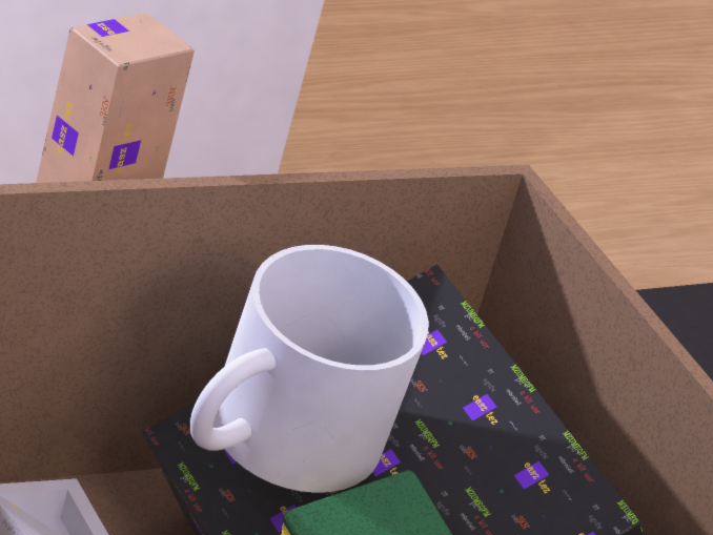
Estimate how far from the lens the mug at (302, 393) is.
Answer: 1.43 metres
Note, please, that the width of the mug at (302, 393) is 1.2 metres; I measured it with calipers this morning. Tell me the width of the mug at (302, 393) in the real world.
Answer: I think there's been a mix-up: it looks like 0.08 metres, not 1.2 metres.
